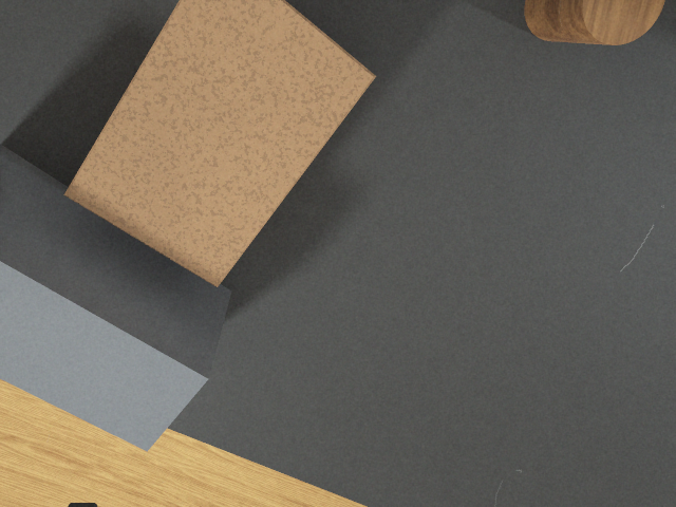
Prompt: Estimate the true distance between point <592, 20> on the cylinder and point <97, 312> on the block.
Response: ~19.7 cm

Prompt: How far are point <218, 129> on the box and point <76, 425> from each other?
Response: ~138.5 cm

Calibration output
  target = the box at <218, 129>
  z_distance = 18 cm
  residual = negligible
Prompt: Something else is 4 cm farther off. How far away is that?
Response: 22 cm

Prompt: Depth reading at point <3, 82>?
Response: ~21.4 cm

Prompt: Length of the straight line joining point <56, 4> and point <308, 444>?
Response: ~25.2 cm

